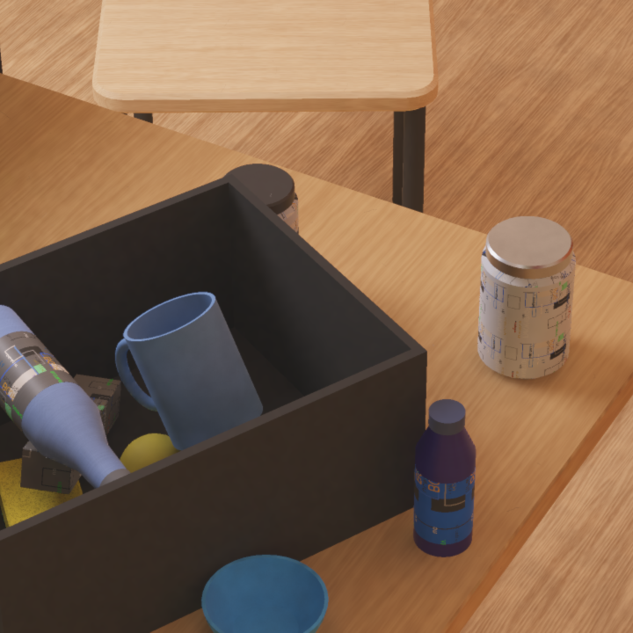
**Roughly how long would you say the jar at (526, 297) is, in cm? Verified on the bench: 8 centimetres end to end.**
8

